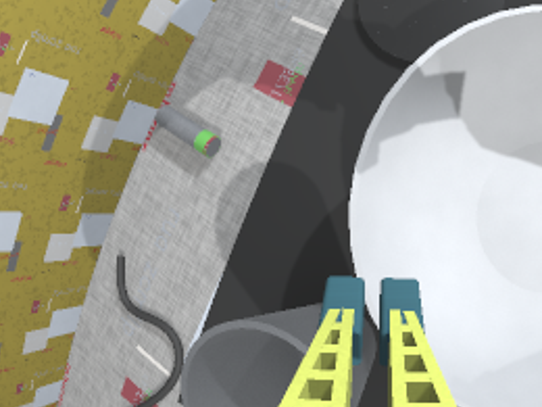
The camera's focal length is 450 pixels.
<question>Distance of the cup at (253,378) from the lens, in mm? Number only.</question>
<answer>217</answer>
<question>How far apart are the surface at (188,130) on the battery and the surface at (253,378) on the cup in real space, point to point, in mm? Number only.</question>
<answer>154</answer>
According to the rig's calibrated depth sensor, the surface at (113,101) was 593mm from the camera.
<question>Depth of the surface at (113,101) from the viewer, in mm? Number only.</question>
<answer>593</answer>
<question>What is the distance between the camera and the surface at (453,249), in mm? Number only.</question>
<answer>215</answer>
